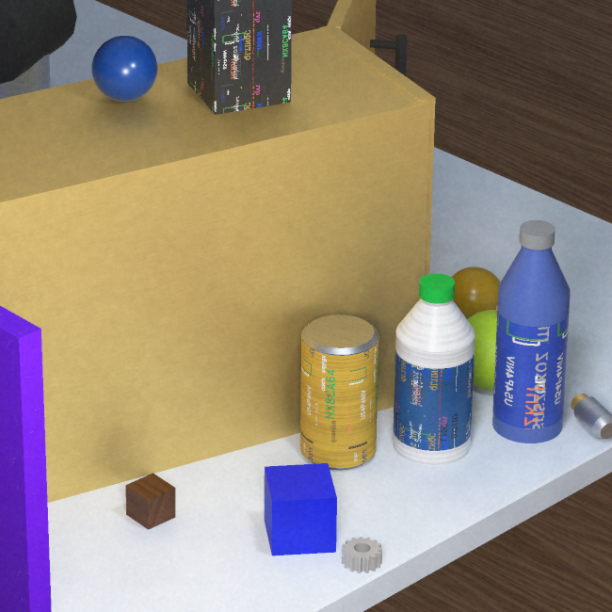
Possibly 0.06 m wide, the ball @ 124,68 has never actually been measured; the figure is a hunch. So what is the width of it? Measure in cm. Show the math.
Depth ≈ 248.2 cm
Edge pixels: (91, 68), (156, 68)
Span in the image = 156 - 91 = 65 px
Focal length ≈ 2910 px
Actual span = depth × span in the image / focal length = 248.2 × 65 / 2910 = 5.5 cm
